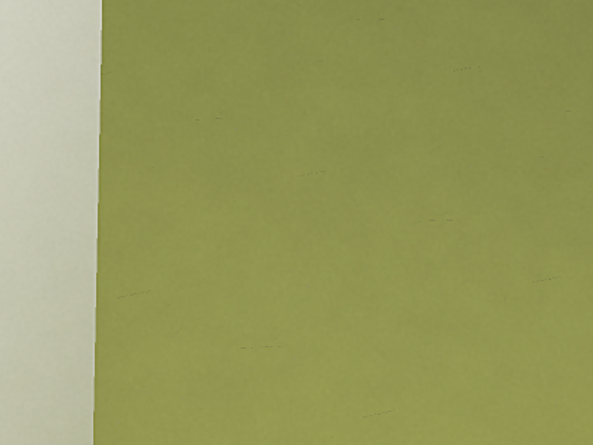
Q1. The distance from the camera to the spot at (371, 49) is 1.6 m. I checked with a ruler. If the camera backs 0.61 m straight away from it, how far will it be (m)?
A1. It works out to 2.21 m.

